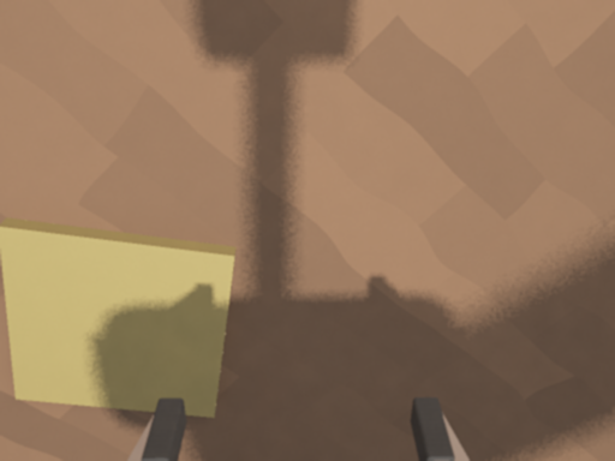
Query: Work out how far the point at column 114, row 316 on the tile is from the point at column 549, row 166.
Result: My estimate is 17.7 cm.
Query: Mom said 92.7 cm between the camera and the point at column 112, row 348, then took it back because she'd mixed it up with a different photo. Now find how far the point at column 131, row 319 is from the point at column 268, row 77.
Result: It comes to 11.1 cm.
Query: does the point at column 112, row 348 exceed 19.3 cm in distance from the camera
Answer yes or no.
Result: yes
